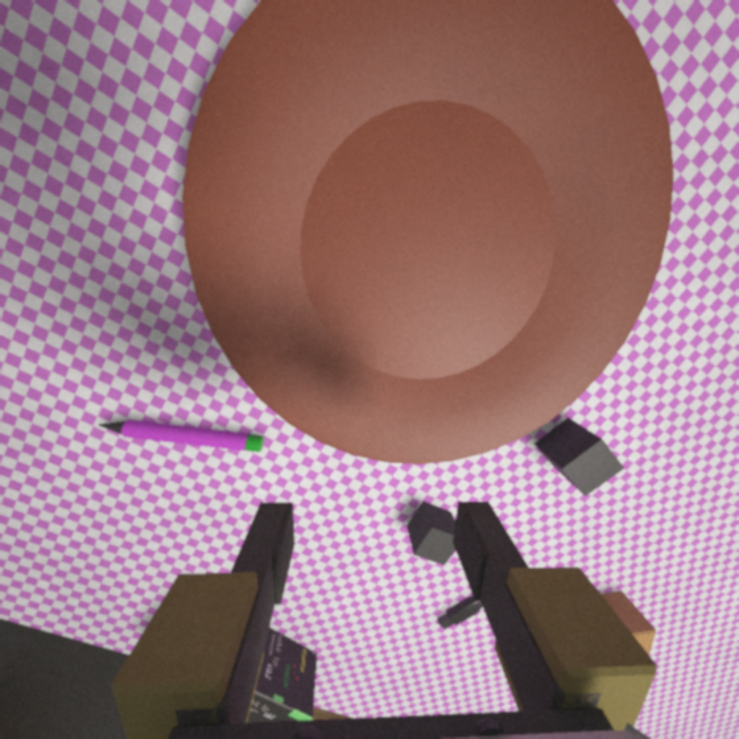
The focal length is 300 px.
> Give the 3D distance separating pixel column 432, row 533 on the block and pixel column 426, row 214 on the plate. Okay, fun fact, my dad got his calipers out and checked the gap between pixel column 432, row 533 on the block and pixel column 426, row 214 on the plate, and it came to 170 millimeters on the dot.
170 millimeters.
